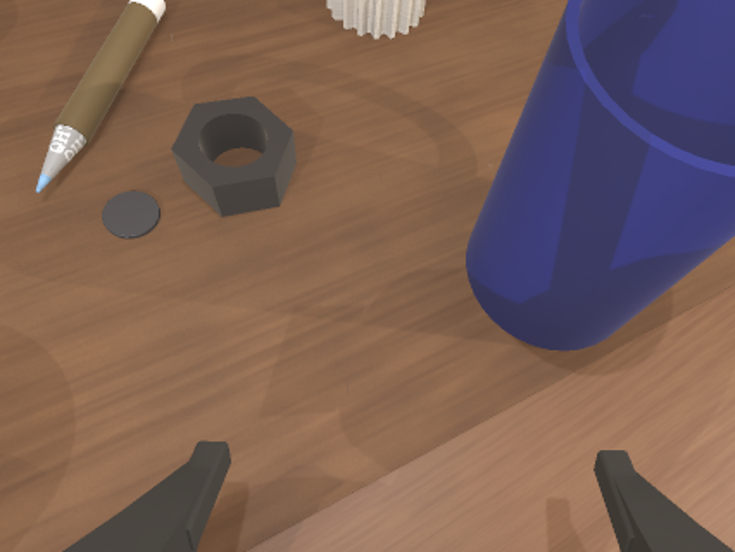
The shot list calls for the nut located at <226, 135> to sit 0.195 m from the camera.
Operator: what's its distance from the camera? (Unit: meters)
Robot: 0.239 m.
